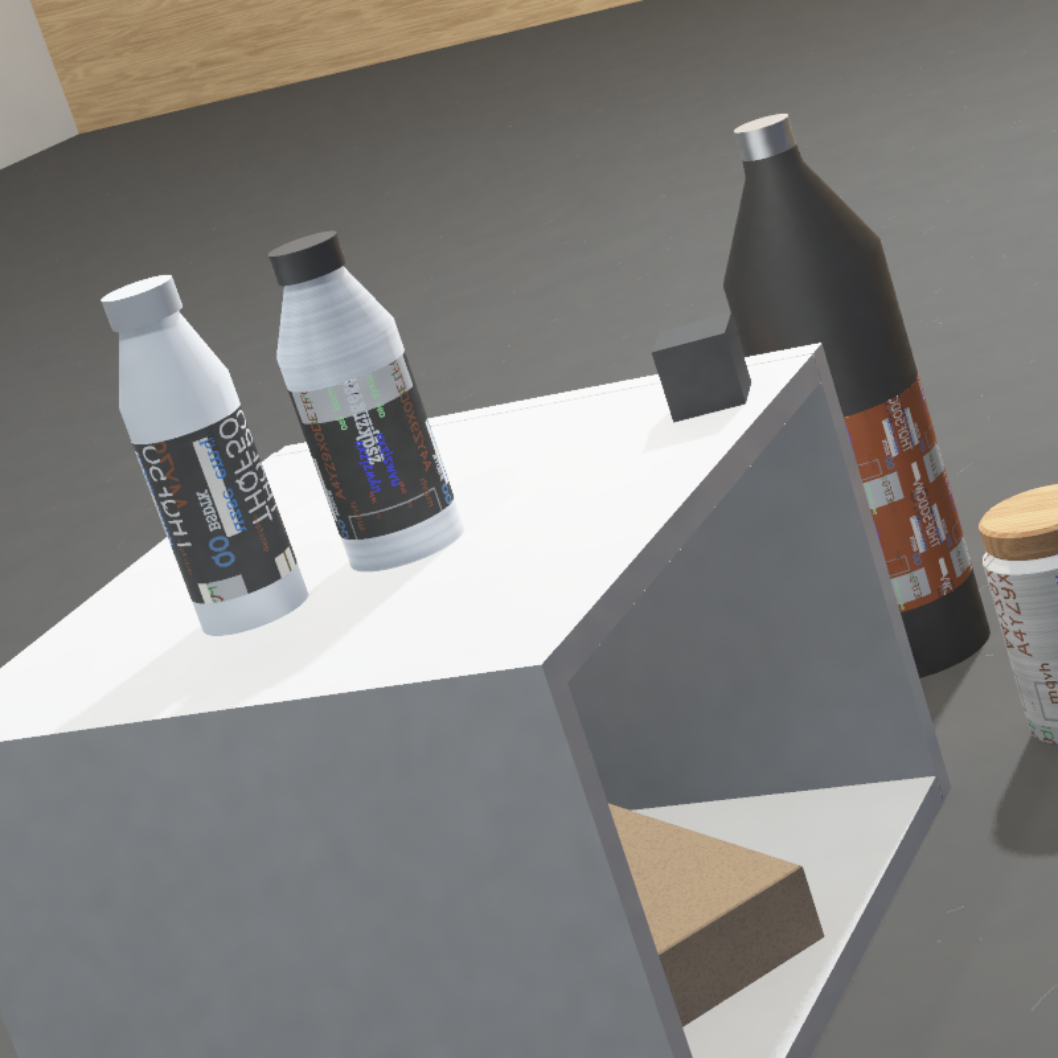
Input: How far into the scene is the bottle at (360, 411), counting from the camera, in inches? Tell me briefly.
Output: 43.3 inches.
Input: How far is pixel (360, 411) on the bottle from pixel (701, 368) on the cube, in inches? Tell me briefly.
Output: Estimated: 6.8 inches.
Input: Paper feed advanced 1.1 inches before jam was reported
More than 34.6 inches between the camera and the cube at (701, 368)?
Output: Yes
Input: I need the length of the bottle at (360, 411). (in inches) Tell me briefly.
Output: Roughly 5.6 inches at its longest.
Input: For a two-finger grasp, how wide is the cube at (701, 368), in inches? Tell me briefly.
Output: Roughly 1.5 inches.
